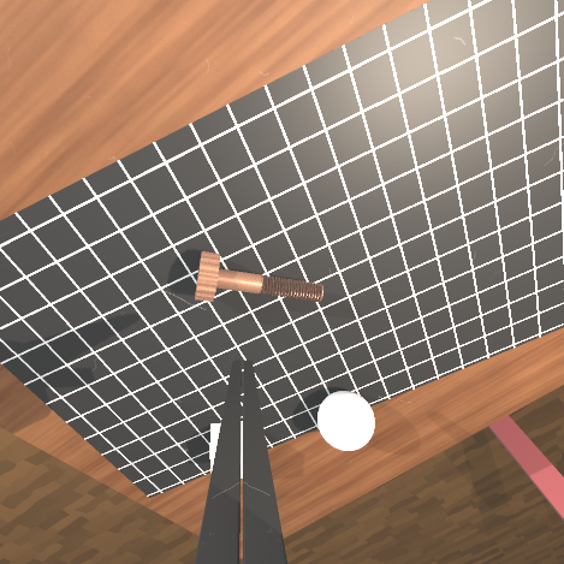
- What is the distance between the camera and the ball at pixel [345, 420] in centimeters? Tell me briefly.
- The ball at pixel [345, 420] is at a depth of 26 cm.
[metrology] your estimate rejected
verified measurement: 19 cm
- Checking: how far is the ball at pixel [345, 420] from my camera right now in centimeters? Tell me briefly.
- The depth of the ball at pixel [345, 420] is 19 cm.
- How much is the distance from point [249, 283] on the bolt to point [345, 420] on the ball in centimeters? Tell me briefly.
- The distance from point [249, 283] on the bolt to point [345, 420] on the ball is 9.1 cm.
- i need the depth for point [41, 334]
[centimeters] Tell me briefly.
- The depth of point [41, 334] is 16.9 cm.
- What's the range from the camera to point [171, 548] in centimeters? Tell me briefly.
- The camera sees point [171, 548] at a depth of 140.7 cm.
